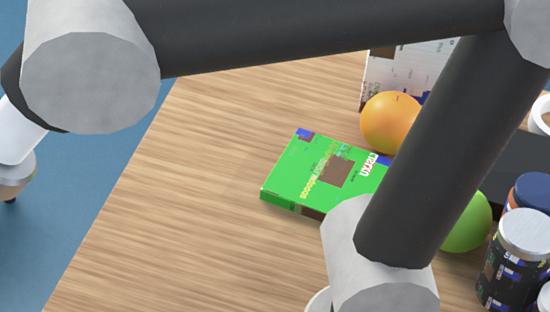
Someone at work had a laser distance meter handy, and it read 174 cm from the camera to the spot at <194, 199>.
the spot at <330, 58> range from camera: 202.4 cm
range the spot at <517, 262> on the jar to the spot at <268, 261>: 39.4 cm
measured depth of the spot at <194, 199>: 174 cm
